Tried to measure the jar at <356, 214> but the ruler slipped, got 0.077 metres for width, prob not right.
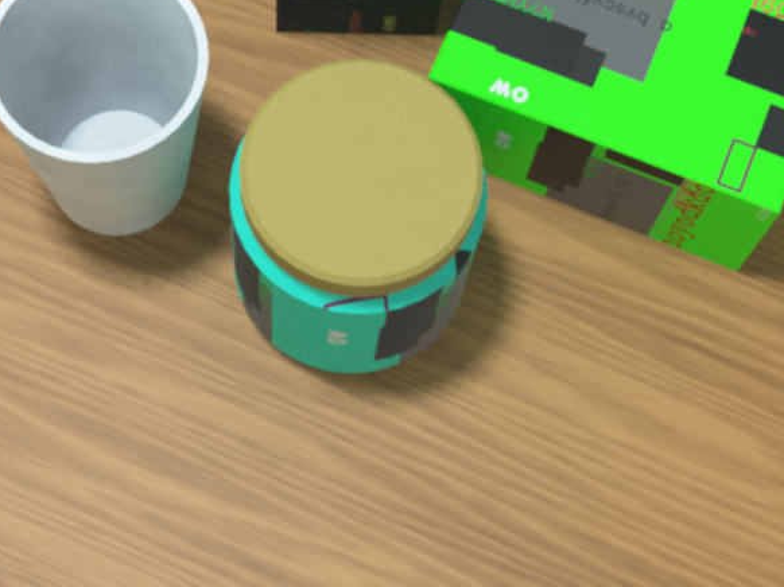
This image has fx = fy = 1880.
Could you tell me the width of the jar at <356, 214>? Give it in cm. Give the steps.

Distance ~ 60.2 cm
Endpoints: (232, 216), (485, 216)
Size in the image = 485 - 232 = 253 px
Real size = distance * size in the image / focal length = 60.2 * 253 / 1880 = 8.1 cm
